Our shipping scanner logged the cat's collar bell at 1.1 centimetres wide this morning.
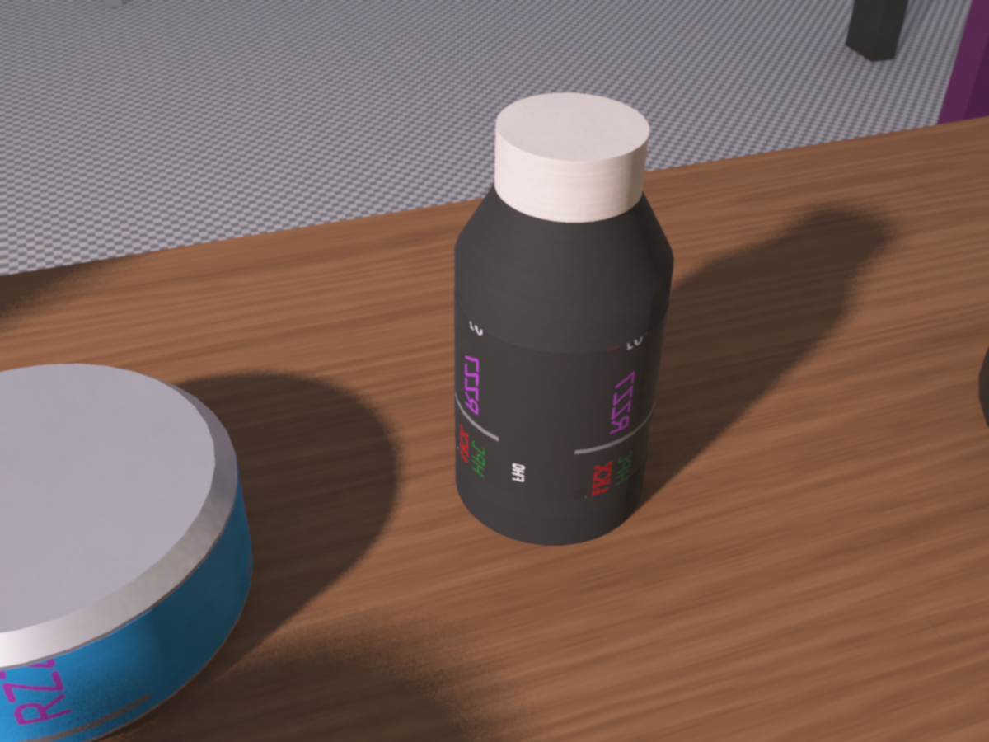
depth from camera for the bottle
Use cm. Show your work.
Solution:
Actual size ≈ 4.5 cm
Endpoints: (454, 319), (666, 319)
Size in pixels = 666 - 454 = 212 px
Focal length ≈ 1100 px
Distance from the camera = focal length · actual size / size in pixels = 1100 · 4.5 / 212 = 23.3 cm
